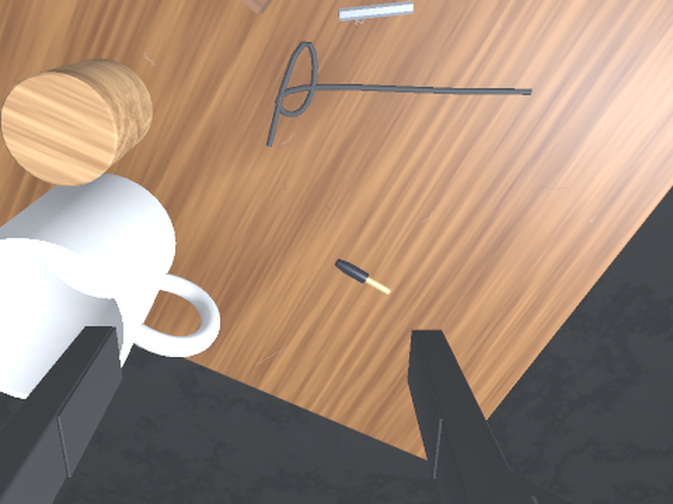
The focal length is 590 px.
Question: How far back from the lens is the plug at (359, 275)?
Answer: ~35.2 cm.

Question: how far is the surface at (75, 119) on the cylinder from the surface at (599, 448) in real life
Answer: ~156.3 cm.

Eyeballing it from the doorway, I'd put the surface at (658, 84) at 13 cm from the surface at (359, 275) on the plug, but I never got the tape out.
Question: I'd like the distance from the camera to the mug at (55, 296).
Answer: ~33.1 cm.

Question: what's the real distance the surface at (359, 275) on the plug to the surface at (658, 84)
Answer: ~19.6 cm.

